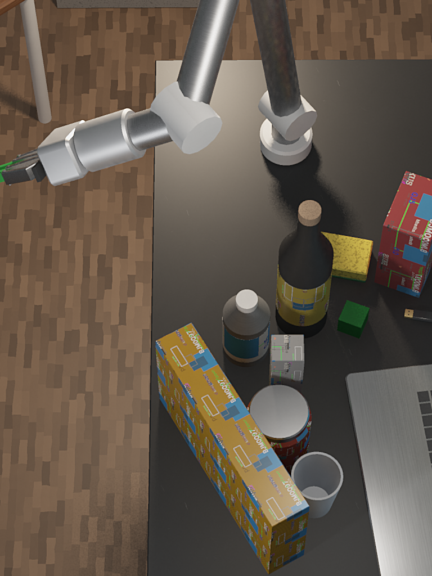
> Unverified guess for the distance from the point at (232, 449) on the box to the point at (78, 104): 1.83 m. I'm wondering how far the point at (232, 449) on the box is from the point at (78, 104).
roughly 1.64 m
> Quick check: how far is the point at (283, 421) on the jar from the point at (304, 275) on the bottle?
roughly 0.2 m
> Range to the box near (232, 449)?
roughly 2.29 m
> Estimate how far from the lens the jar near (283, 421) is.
roughly 2.37 m
